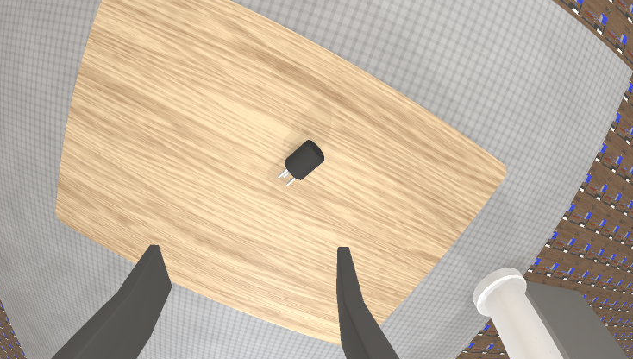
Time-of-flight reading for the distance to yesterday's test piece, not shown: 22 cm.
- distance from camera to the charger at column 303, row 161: 34.5 cm.
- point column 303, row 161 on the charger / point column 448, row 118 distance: 17 cm.
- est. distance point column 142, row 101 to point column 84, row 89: 8.5 cm.
